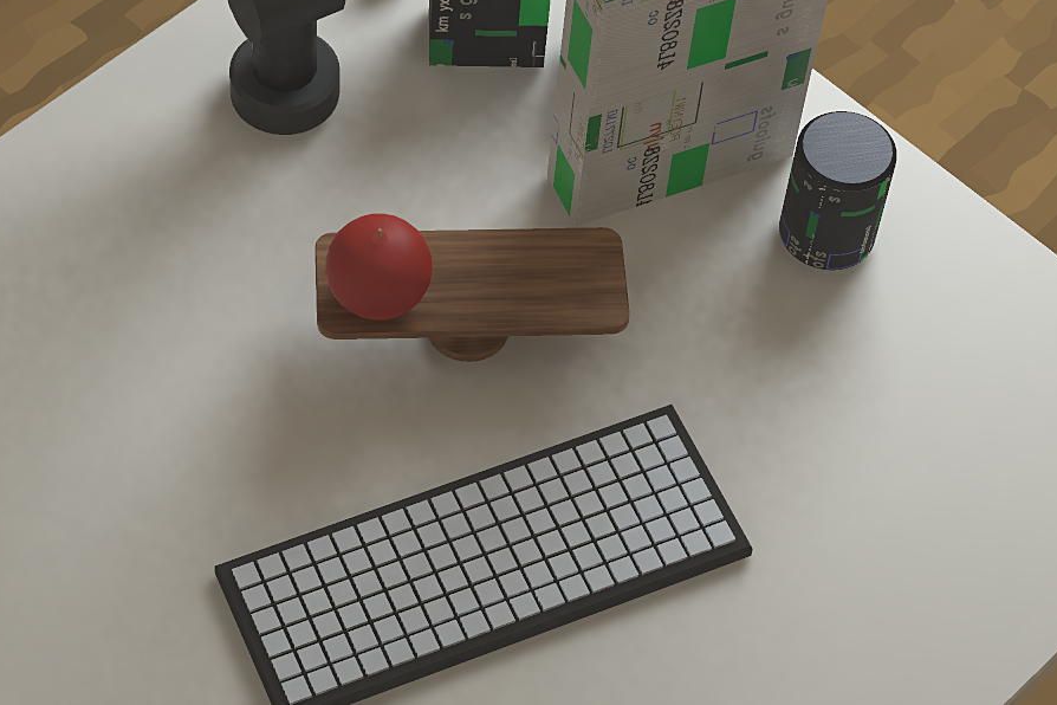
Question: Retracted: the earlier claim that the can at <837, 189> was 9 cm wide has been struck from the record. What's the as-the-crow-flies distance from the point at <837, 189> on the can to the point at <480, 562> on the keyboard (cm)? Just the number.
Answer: 38

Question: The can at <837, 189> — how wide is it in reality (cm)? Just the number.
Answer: 7

